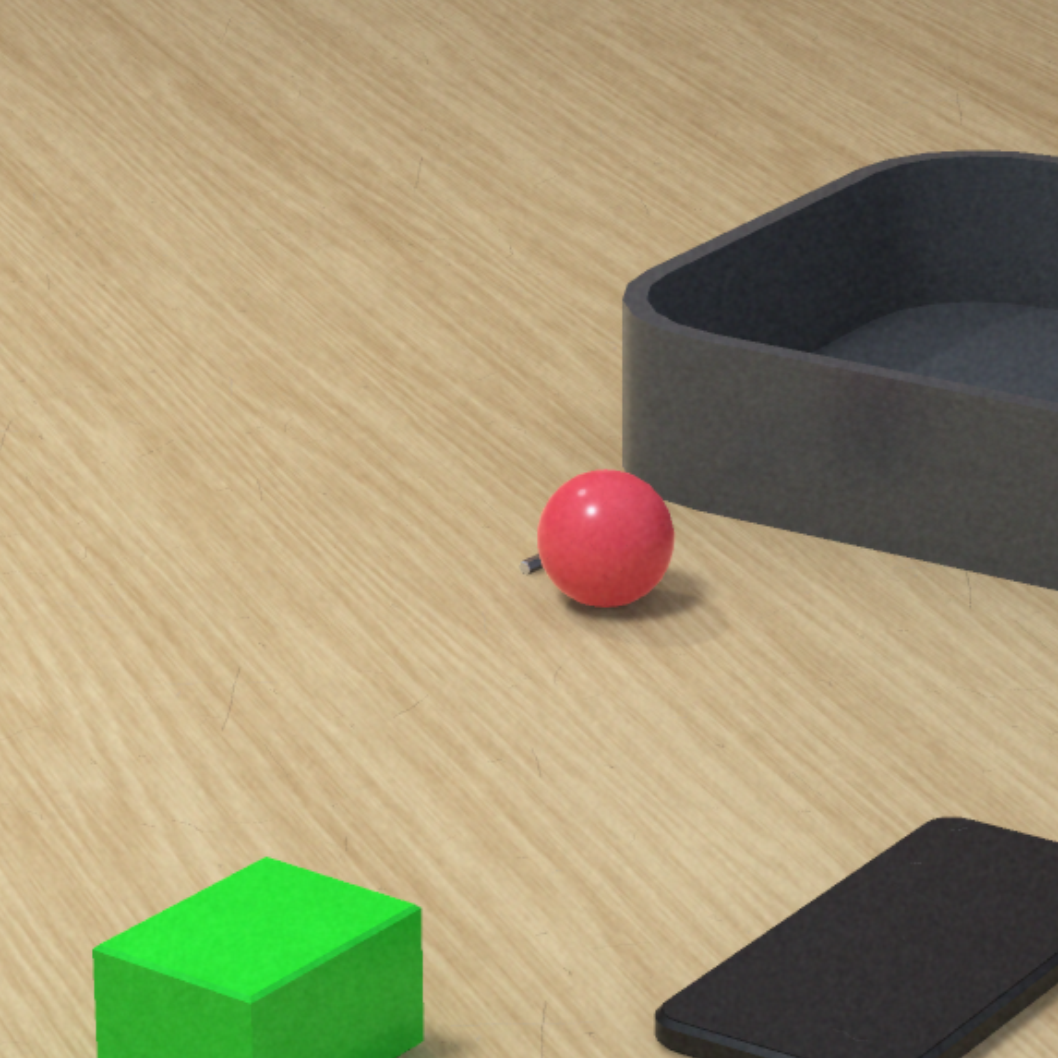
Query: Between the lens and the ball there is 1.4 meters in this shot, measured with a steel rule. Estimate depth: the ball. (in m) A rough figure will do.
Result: 1.4 meters
